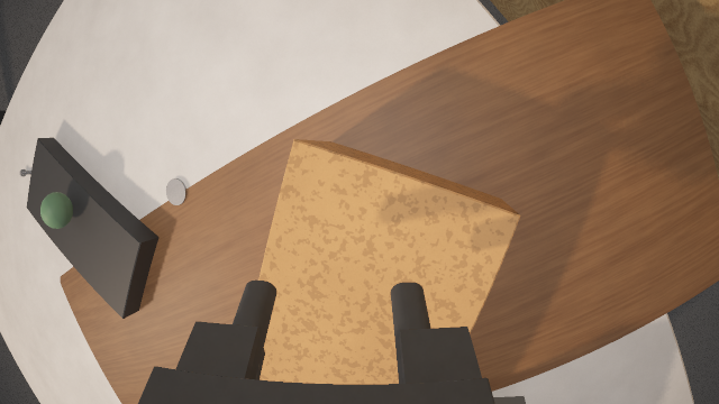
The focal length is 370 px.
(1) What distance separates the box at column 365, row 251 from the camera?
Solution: 17.1 centimetres.
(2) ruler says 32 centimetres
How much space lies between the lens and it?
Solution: 32 centimetres.
